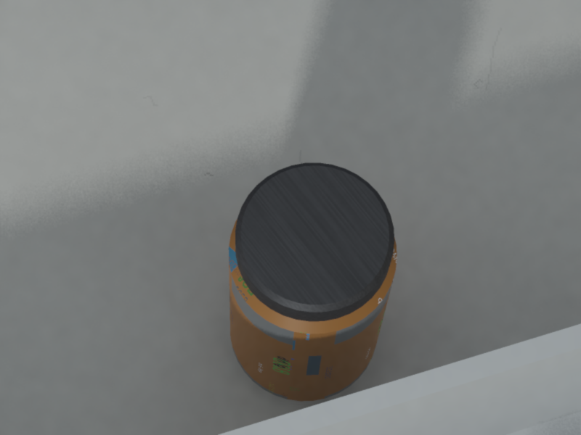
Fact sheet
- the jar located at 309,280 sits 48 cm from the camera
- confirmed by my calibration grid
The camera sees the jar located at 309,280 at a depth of 48 cm.
